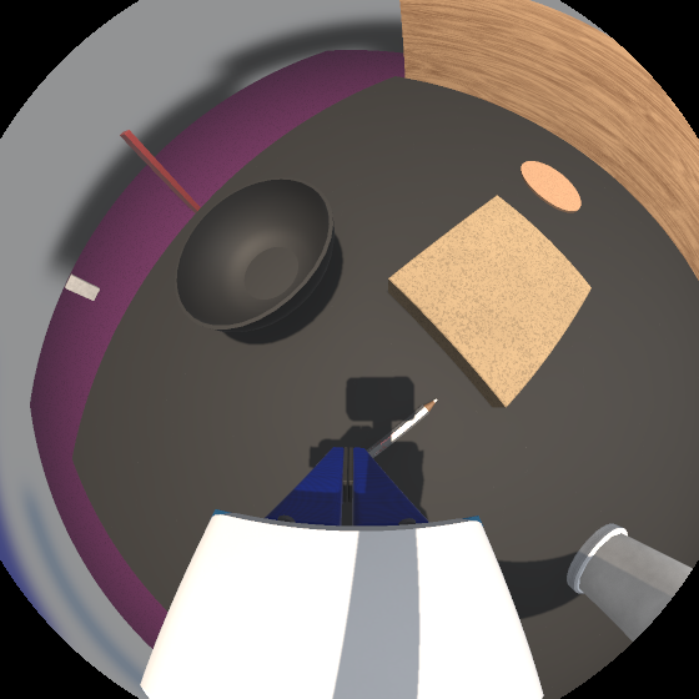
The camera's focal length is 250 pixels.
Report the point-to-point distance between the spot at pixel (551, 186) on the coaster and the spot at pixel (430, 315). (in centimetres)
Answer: 29 centimeters
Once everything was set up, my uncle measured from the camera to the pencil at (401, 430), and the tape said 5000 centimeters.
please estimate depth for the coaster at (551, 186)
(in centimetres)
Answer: 21.4 centimeters
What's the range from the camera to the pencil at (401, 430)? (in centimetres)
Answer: About 18.6 centimeters, going by the photo. Is 5000 centimeters a typo?
